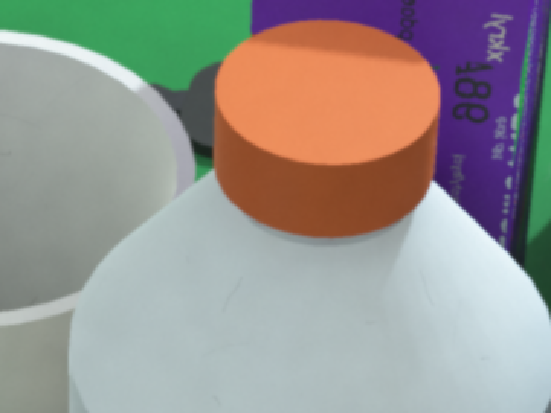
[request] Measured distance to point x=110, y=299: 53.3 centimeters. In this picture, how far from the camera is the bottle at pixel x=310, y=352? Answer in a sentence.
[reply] The distance between the lens and the bottle at pixel x=310, y=352 is 50.9 centimeters.
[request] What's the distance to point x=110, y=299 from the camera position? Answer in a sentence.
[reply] Seen from the camera, point x=110, y=299 lies at a depth of 53.3 centimeters.
